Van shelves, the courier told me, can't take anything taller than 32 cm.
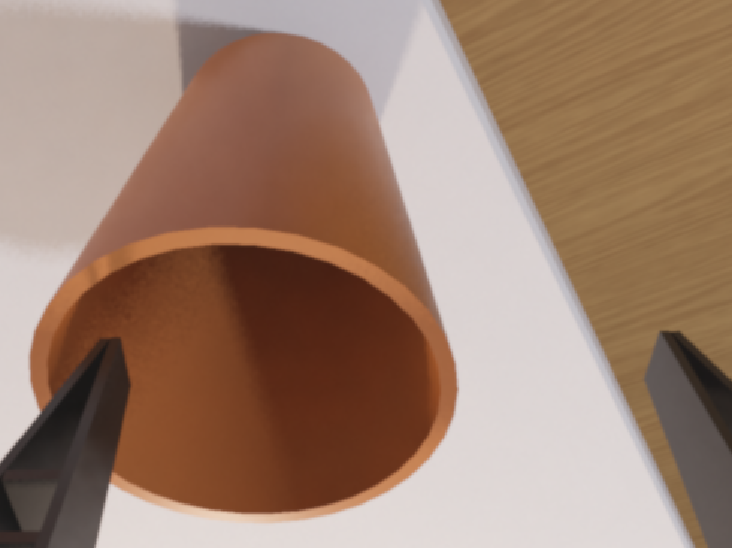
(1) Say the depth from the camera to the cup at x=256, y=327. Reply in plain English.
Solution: Depth: 19 cm.
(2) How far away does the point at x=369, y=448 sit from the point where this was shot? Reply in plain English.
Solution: About 16 cm.
